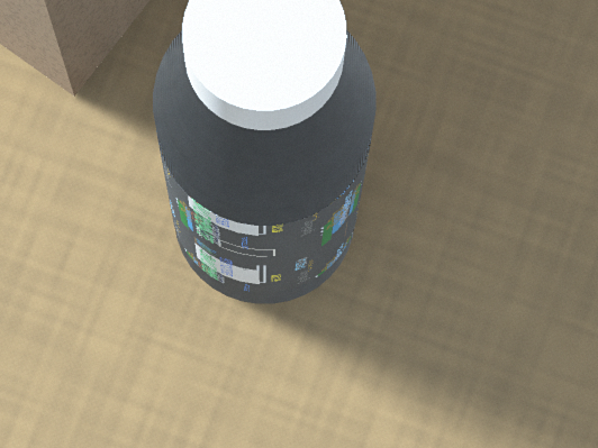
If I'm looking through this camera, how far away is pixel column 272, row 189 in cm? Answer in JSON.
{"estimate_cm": 40.7}
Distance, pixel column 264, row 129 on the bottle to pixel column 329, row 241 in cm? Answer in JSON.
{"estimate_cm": 8.7}
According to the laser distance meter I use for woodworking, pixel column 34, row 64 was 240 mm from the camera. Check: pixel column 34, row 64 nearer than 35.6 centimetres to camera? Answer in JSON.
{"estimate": true}
